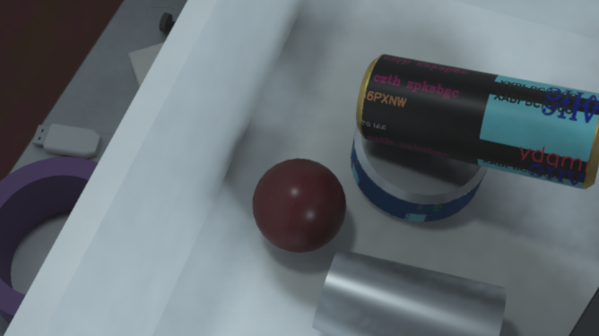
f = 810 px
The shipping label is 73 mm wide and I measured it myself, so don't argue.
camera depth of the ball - 465 mm
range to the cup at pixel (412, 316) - 424 mm
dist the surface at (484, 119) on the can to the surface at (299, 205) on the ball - 113 mm
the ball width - 55 mm
